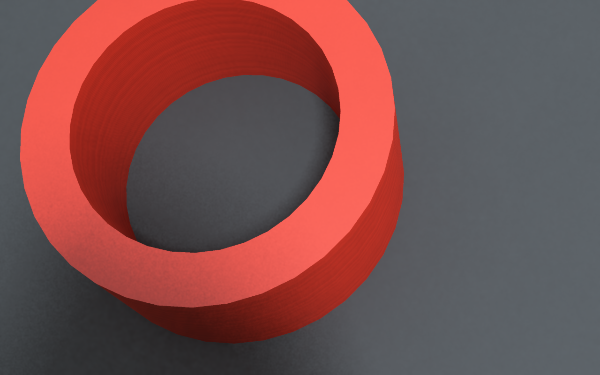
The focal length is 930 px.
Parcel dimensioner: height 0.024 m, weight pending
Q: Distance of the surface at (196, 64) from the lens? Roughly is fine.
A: about 0.3 m
